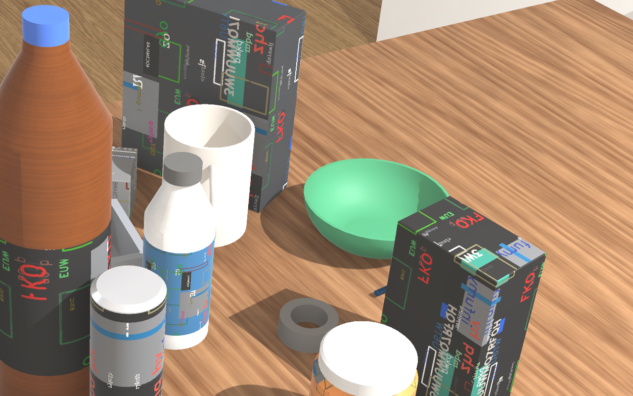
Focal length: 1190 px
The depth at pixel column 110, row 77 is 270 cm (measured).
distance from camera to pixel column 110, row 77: 270 cm.
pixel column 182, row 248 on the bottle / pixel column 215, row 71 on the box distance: 22.1 cm.
